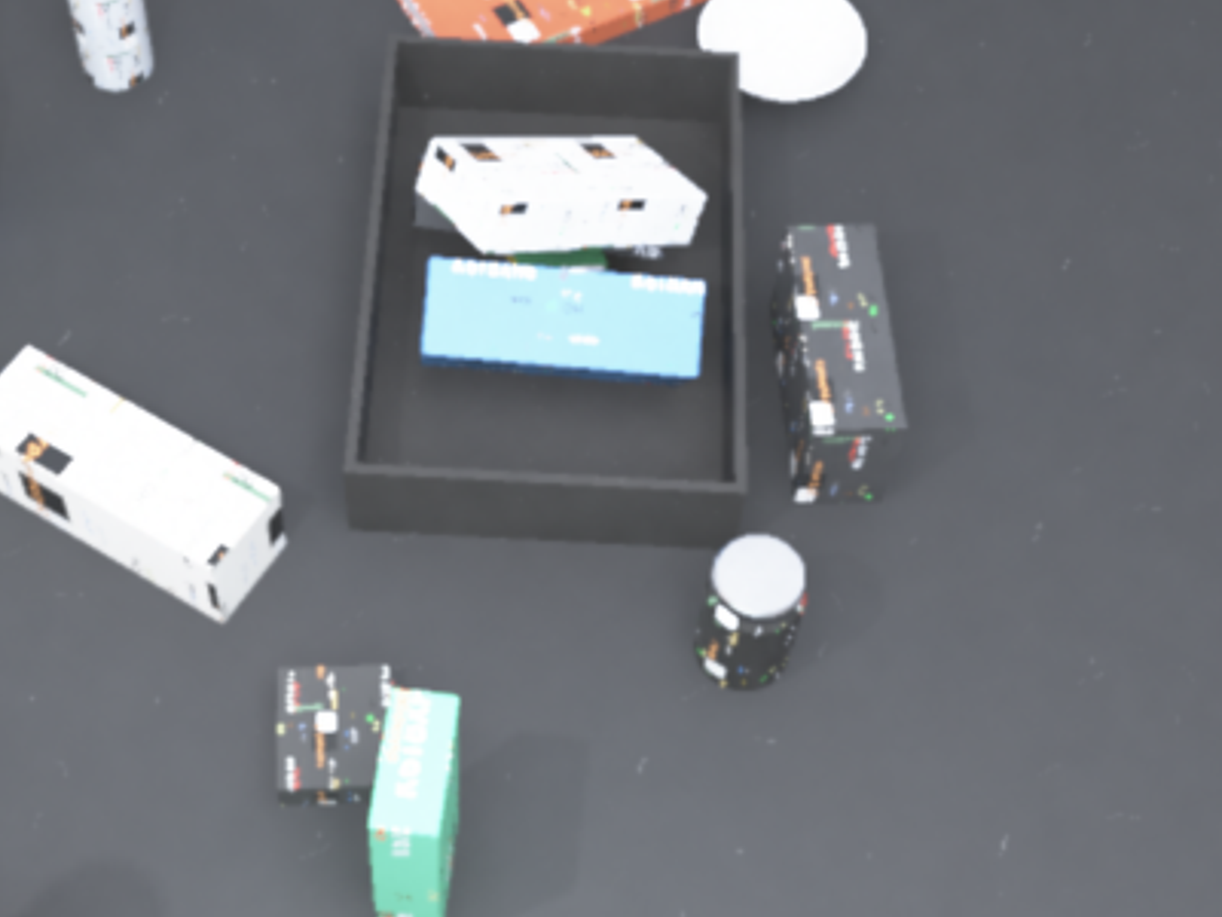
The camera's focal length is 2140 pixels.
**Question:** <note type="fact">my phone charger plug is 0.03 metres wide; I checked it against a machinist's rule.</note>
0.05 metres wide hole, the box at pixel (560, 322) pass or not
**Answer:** Nope

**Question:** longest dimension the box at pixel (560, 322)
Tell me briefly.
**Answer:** Roughly 0.18 metres at its longest.

